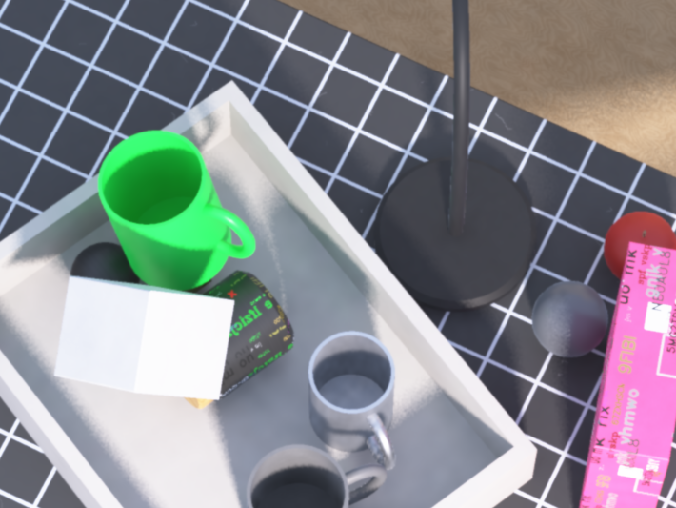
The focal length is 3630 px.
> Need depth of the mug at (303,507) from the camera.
roughly 292 cm
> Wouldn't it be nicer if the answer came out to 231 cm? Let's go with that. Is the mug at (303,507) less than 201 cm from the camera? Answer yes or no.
no
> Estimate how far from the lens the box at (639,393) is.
roughly 272 cm
